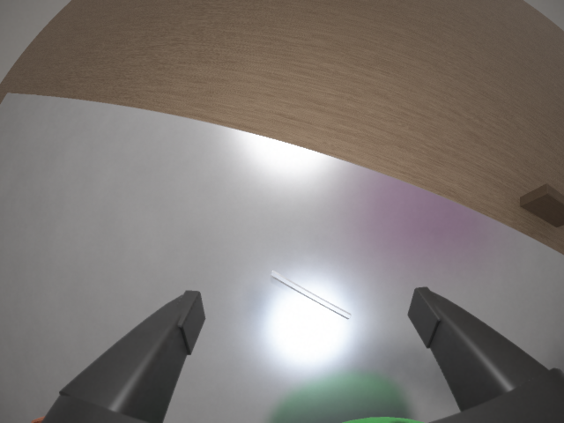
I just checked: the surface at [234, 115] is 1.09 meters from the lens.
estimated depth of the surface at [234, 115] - 1.09 meters
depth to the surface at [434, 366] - 0.18 meters
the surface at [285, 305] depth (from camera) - 0.2 meters
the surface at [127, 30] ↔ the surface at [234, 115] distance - 1.45 meters
